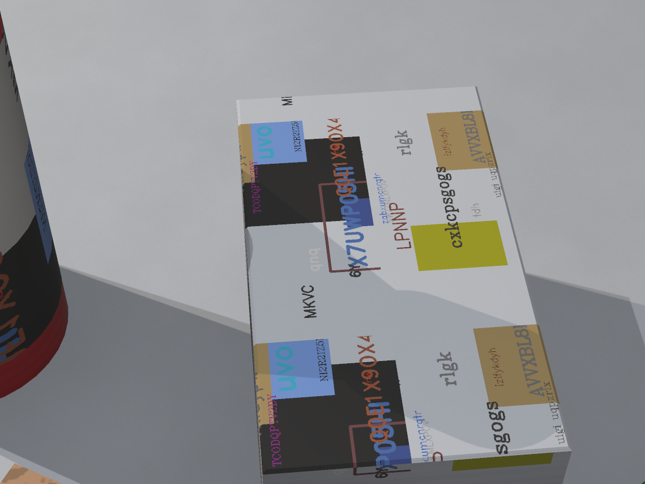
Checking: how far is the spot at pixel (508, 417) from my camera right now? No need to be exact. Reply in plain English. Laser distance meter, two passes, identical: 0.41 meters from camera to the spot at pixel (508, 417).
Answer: The spot at pixel (508, 417) is at a depth of 0.41 meters.
